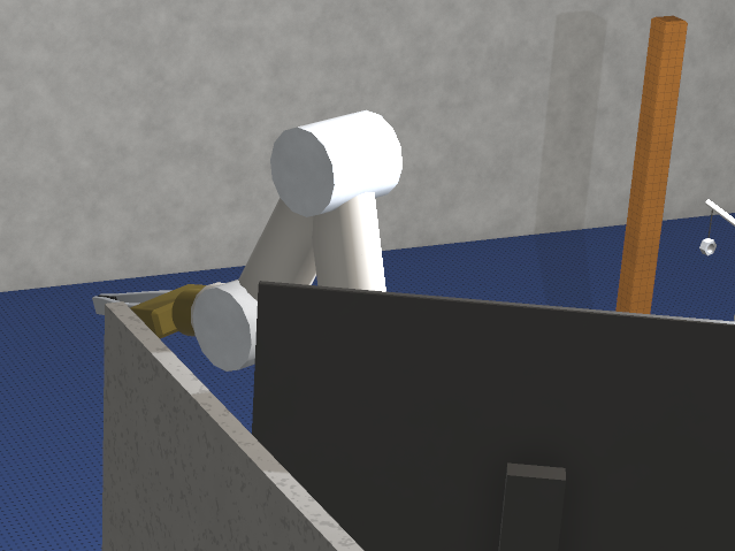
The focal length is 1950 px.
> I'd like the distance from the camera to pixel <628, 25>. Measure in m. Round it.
5.2 meters
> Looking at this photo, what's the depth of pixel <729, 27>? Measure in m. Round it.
5.3 meters
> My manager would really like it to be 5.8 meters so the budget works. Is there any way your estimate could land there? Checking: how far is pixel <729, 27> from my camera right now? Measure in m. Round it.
5.3 meters
